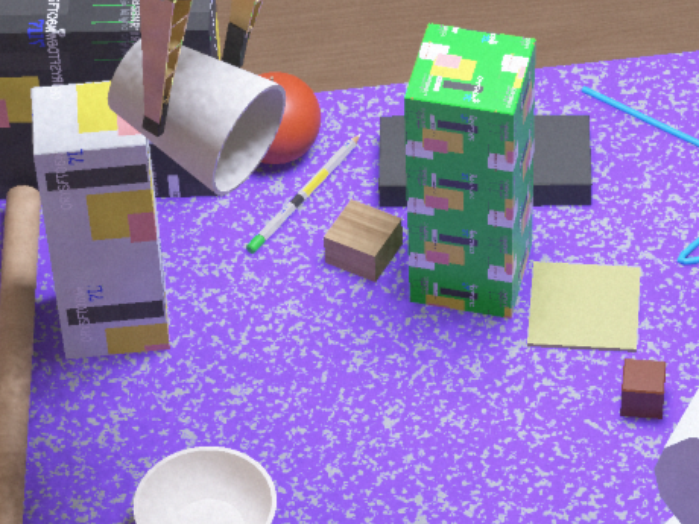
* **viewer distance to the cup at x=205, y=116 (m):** 1.82
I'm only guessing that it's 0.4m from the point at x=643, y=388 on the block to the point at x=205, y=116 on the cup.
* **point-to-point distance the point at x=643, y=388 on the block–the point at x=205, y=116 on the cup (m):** 0.38
